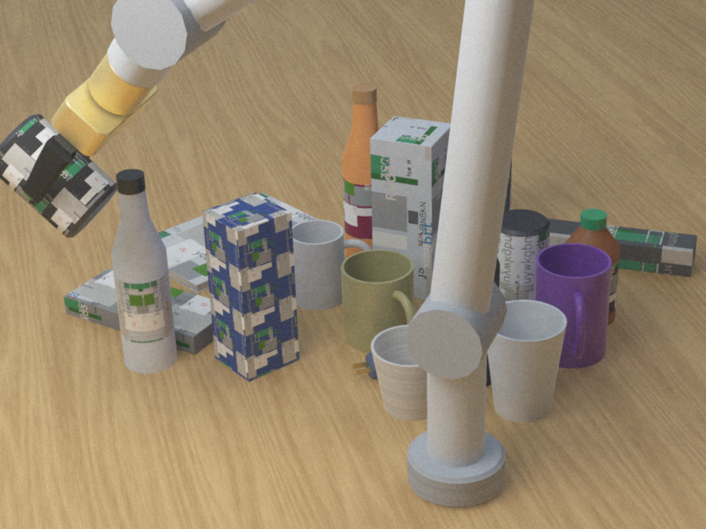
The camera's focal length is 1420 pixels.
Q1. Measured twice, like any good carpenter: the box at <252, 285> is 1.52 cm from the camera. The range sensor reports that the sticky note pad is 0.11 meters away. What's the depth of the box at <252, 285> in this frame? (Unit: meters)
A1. It looks closer to 1.52 meters, so I'd double-check that 1.52 cm.

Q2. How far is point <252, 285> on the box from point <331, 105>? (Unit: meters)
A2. 0.82 meters

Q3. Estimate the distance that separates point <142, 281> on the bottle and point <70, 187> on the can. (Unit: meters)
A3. 0.18 meters

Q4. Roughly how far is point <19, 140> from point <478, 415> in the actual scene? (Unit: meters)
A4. 0.52 meters

